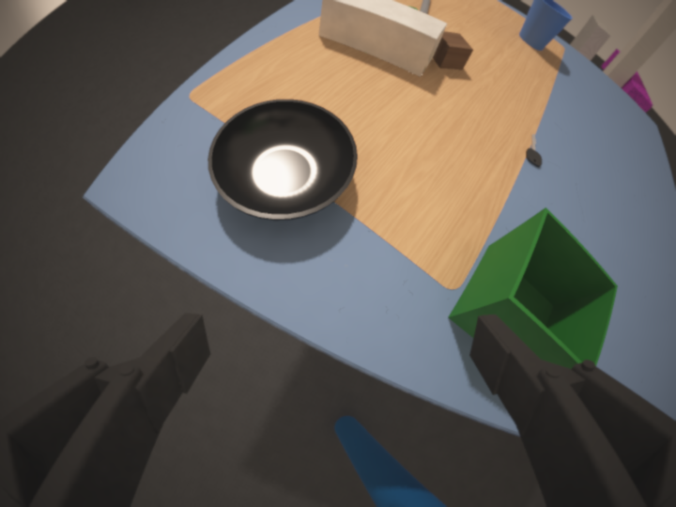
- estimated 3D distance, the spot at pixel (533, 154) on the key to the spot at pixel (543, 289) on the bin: 0.165 m
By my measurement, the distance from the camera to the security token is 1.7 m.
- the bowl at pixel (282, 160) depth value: 0.25 m
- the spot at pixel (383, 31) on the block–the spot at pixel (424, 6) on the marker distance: 0.19 m
